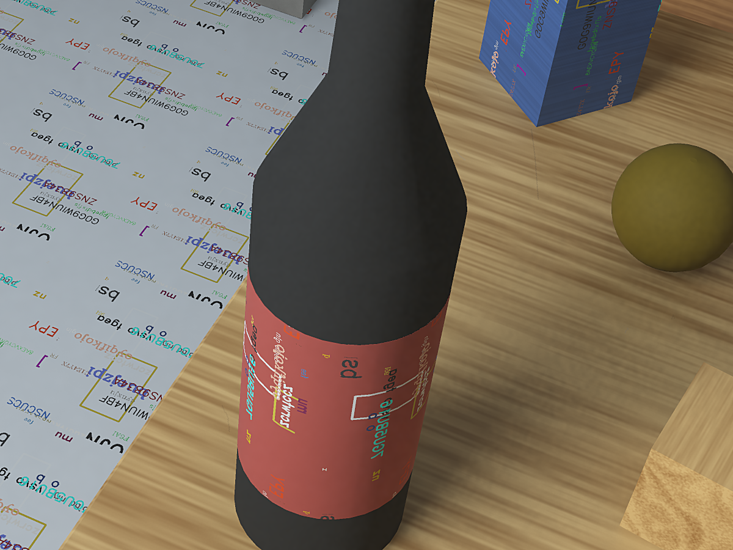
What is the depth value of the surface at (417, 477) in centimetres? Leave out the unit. 65.1
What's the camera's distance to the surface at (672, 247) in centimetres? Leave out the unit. 71.9
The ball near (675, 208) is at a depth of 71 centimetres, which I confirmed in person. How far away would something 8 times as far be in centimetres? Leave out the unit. 568
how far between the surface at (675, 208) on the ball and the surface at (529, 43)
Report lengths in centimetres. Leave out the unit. 15.1
